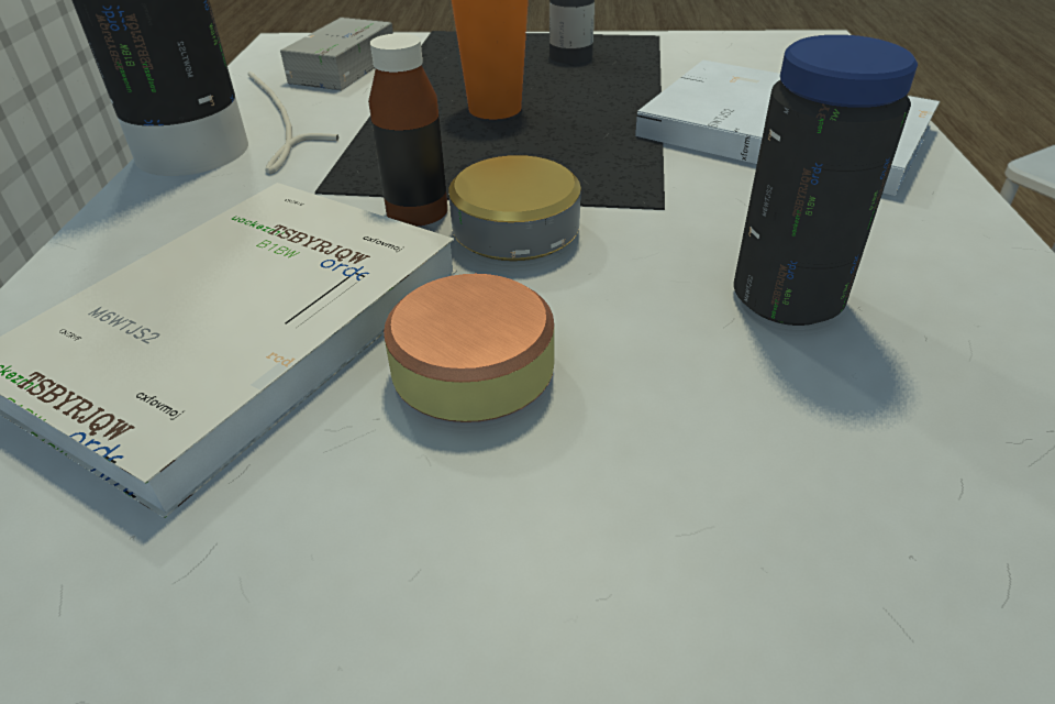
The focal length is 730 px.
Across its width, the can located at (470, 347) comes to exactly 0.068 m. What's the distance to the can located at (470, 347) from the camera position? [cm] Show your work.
True size: about 6.8 cm (your figure)
Edge pixels: (386, 348), (553, 348)
Size in pixels = 553 - 386 = 167 px
Distance = focal length * true size / size in pixels = 730 * 6.8 / 167 = 29.7 cm
